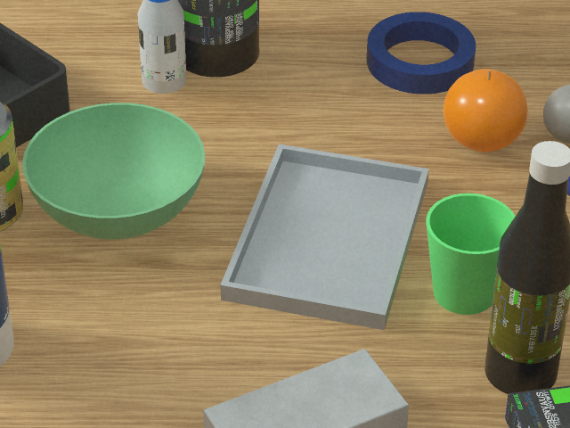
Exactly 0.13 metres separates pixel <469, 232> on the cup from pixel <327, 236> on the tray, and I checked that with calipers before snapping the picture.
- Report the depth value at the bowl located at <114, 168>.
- That's 1.5 metres.
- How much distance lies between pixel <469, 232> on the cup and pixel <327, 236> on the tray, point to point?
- According to the information above, 0.13 metres.
